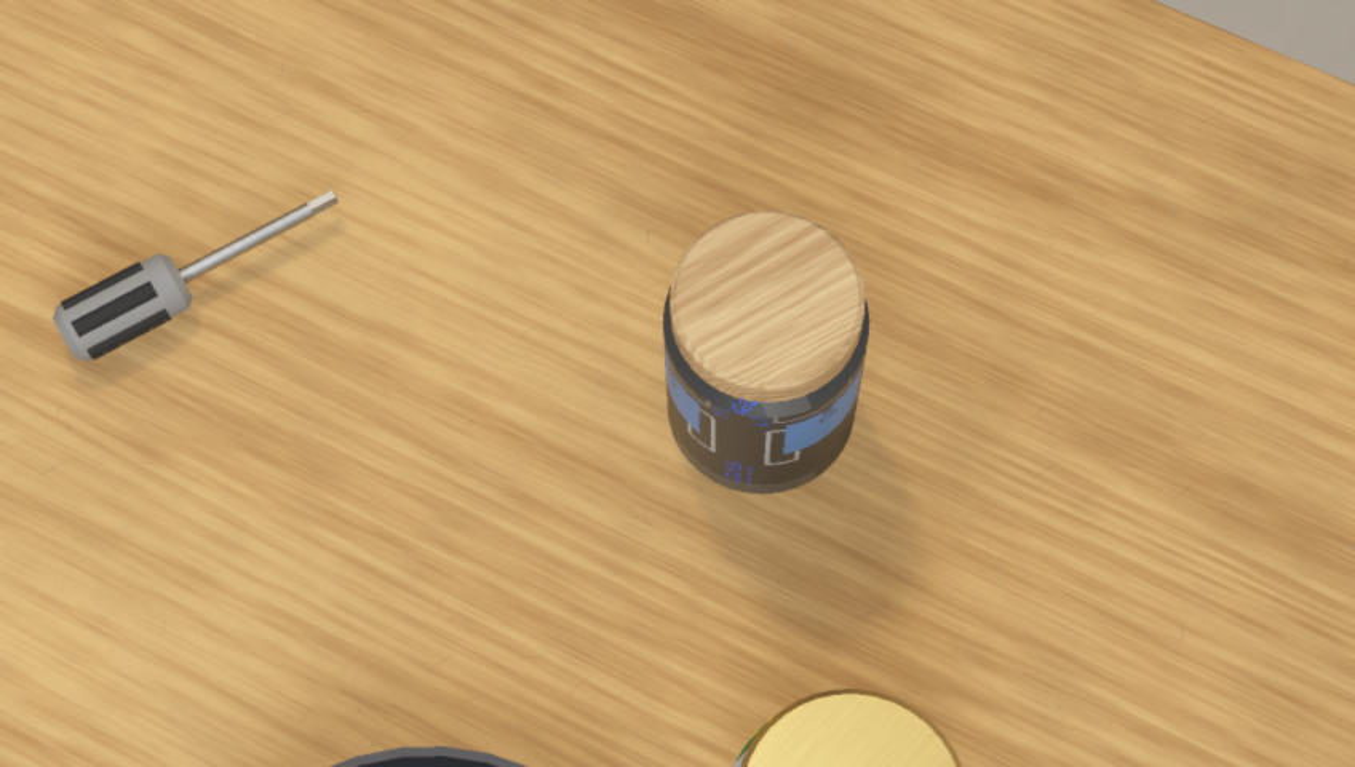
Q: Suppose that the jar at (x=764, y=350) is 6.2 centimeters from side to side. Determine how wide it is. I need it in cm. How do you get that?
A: Physical span = 6.2 cm, as given
Answer: 6.2 cm
